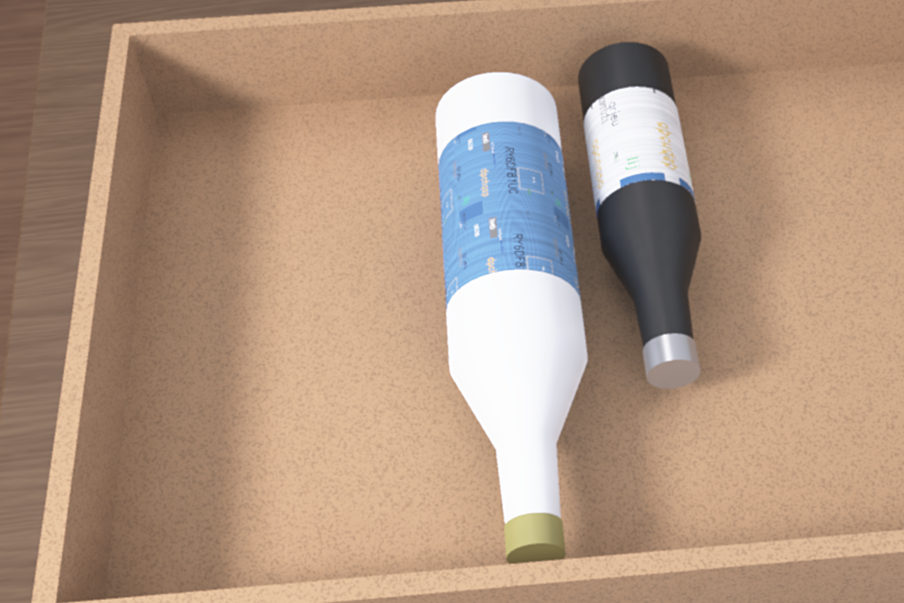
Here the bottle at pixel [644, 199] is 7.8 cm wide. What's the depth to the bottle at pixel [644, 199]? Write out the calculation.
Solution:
Physical size ≈ 7.8 cm (your figure)
Opposite edges: (598, 224), (695, 206)
Apparent size = √((695 - 598)² + (224 - 206)²) = 99 px
Focal length ≈ 1370 px
Distance = focal length · physical size / apparent size = 1370 · 7.8 / 99 = 107.9 cm
